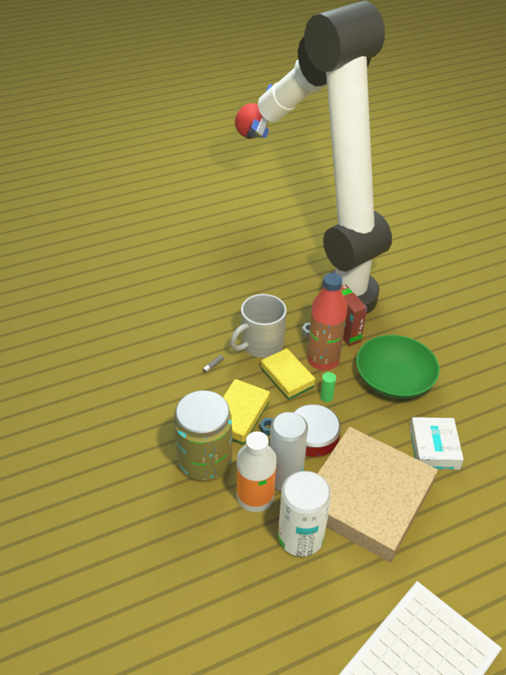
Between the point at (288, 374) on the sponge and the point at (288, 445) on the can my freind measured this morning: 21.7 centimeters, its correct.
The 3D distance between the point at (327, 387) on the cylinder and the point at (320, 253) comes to 36.4 centimeters.
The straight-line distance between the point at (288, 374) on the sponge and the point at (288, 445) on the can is 21.7 centimeters.
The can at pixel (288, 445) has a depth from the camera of 89.1 centimeters.
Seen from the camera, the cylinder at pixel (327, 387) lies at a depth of 105.8 centimeters.
